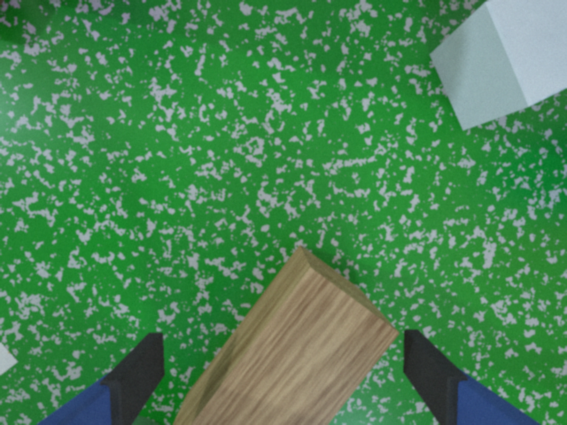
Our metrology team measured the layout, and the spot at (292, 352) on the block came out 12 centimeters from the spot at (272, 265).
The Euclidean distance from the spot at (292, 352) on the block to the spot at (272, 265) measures 12 centimeters.
